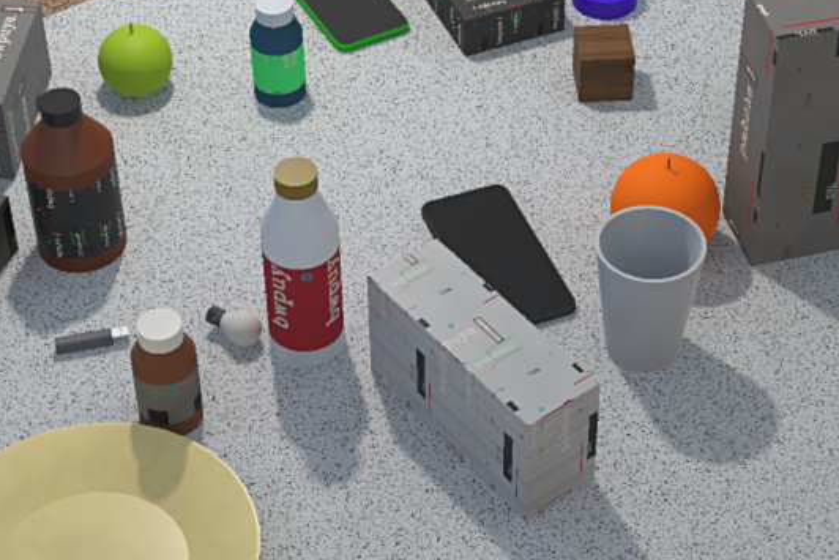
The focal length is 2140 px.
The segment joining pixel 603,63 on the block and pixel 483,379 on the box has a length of 0.41 m.
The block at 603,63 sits 1.73 m from the camera.
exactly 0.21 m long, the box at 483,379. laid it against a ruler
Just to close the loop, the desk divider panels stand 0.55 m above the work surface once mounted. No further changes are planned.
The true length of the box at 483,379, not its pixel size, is 0.21 m.
